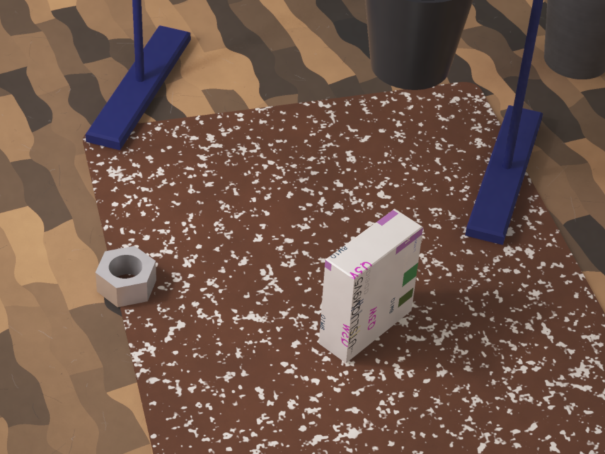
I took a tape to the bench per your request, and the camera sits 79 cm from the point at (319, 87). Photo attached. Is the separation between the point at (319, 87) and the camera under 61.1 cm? No.
